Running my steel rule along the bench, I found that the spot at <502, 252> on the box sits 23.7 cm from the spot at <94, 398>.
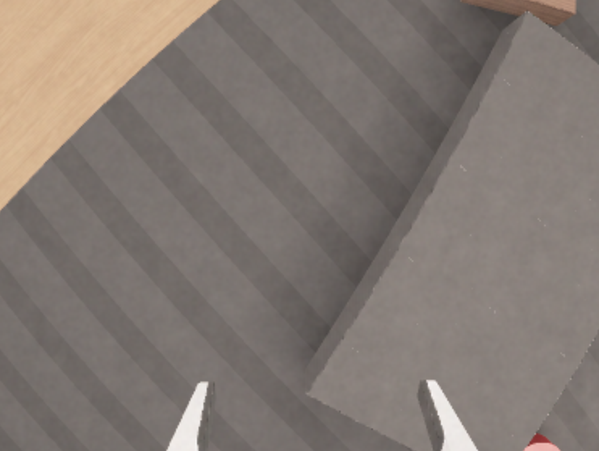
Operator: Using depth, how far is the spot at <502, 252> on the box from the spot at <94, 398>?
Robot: 23.7 cm
